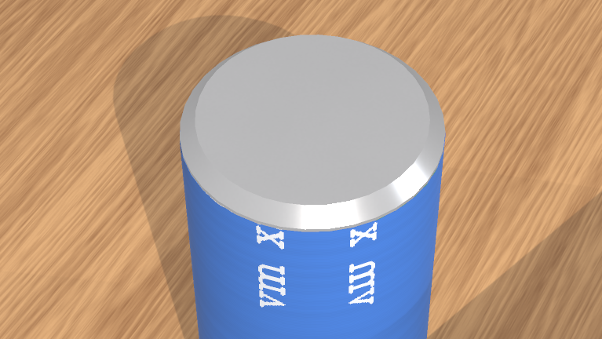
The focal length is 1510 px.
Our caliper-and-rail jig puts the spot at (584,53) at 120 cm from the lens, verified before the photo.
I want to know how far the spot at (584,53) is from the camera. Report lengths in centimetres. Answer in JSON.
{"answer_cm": 120}
